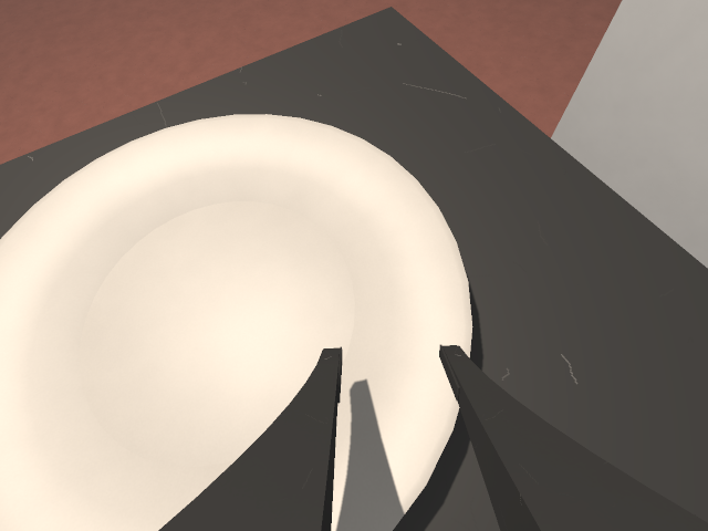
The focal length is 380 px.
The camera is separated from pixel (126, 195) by 19 cm.
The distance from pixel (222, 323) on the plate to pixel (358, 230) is 7 cm.
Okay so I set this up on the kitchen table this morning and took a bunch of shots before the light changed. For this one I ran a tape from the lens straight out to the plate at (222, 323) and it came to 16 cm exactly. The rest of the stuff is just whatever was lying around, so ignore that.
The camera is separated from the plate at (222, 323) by 16 cm.
